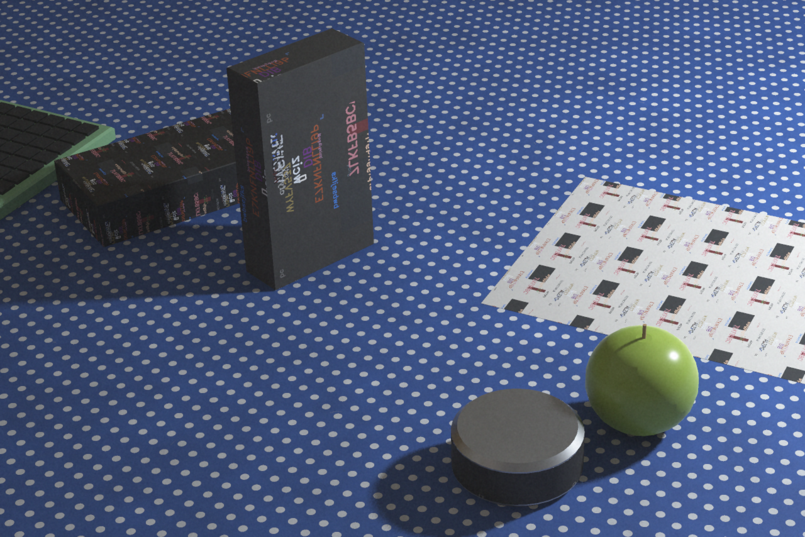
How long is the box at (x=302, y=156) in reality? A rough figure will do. About 18 centimeters
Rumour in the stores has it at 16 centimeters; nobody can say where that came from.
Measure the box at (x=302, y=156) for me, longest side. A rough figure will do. About 18 centimeters
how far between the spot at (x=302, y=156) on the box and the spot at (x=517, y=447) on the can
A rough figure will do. About 31 centimeters
